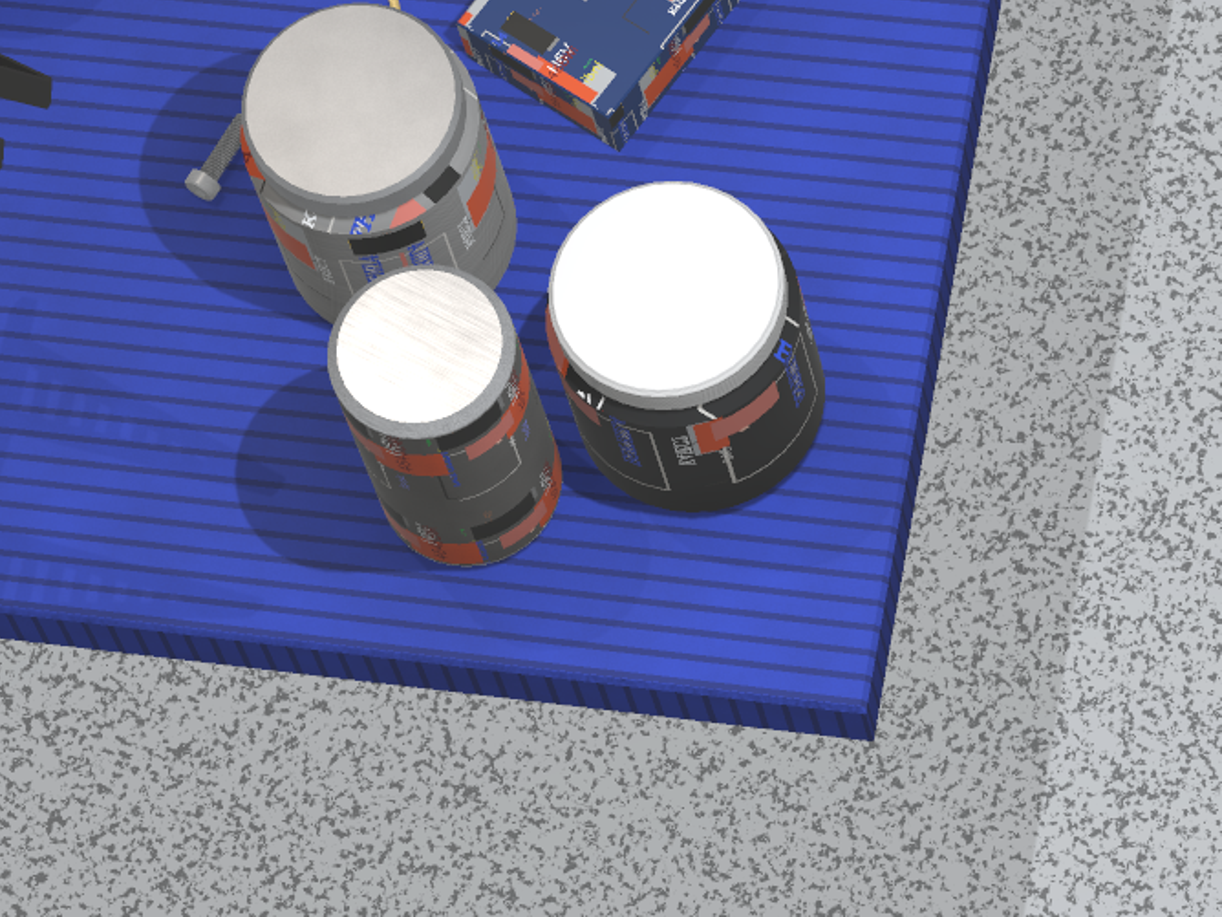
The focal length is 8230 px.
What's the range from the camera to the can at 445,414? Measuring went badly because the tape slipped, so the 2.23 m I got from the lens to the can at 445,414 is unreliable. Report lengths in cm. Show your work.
Physical span ≈ 6.5 cm
Endpoints: (359, 451), (531, 380)
Span in the image = √((531 − 359)² + (451 − 380)²) = 186 px
Distance from the camera = focal length × physical span ÷ span in the image = 8230 × 6.5 ÷ 186 = 287.6 cm
